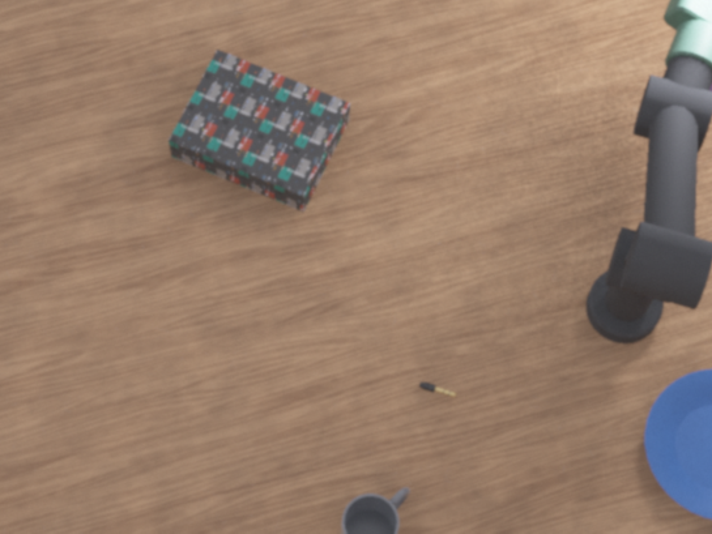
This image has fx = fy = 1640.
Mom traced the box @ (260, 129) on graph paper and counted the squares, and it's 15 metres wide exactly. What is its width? It looks closer to 0.22 metres, so I'd double-check that 15 metres.
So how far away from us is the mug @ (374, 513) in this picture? Roughly 2.19 metres from the viewpoint.
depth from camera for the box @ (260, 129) Its depth is about 2.35 metres.
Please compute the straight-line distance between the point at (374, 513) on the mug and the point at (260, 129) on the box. Around 0.57 metres, point to point.
